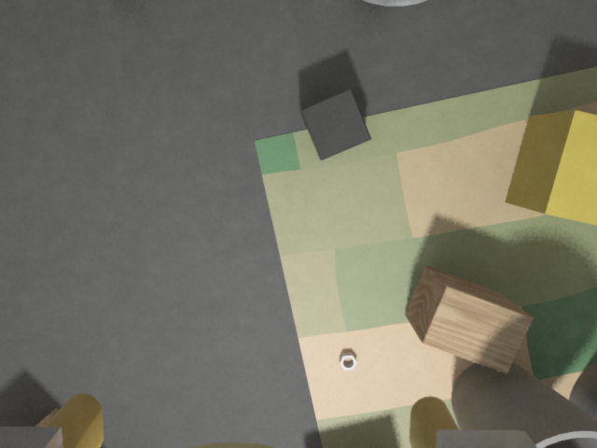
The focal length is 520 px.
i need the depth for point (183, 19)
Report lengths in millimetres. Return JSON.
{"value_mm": 300}
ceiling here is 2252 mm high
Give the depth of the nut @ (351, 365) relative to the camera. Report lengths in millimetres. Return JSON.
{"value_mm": 328}
